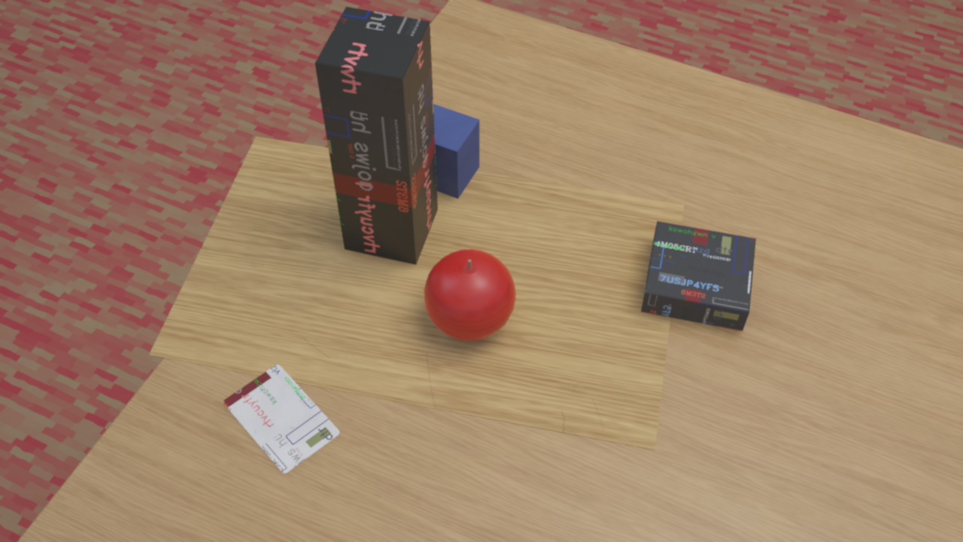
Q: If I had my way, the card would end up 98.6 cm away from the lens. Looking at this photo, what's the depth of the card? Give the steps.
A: Real size: about 5.3 cm
Edges: (254, 440), (306, 395)
Apparent size = sqrt((306 - 254)^2 + (440 - 395)^2) = 69 px
Focal length: about 1020 px
Distance = focal length * real size / apparent size = 1020 * 5.3 / 69 = 78.3 cm
